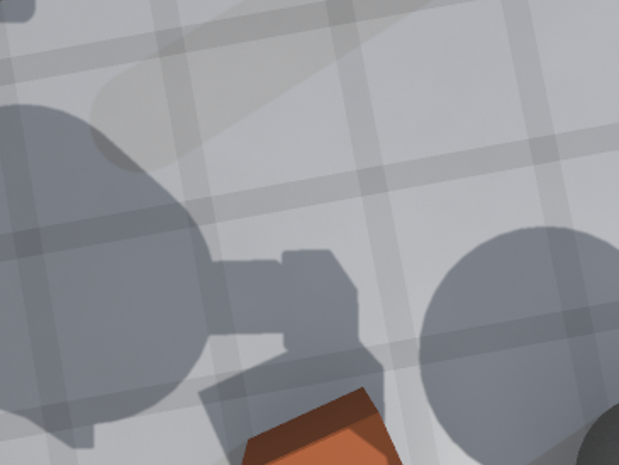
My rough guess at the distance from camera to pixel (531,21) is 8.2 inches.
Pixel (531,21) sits 9.1 inches from the camera.
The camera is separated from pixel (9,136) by 8.8 inches.
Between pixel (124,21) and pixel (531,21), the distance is 5.4 inches.
